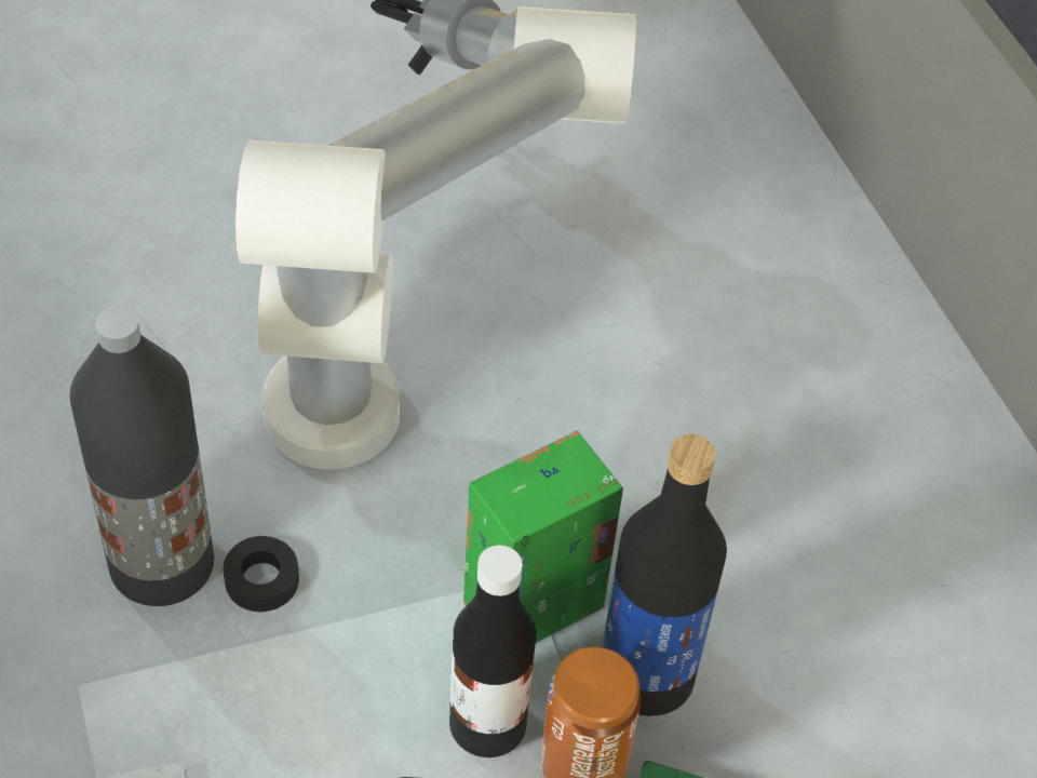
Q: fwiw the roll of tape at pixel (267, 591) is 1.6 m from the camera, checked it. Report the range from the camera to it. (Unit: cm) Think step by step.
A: Distance from the camera ≈ 160.0 cm, as given
No estimate is needed, so the answer is 160.0 cm.
